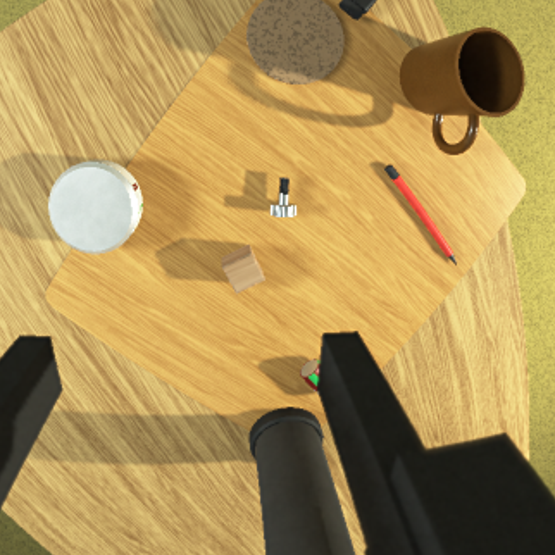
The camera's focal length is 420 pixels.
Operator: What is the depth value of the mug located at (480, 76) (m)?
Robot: 0.34m.
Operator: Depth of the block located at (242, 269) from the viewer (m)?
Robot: 0.39m.
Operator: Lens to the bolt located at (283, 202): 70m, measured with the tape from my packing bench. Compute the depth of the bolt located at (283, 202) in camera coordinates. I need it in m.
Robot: Roughly 0.38m. The 70m figure must have the wrong number or unit.
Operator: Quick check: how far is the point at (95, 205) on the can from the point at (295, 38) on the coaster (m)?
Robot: 0.24m.
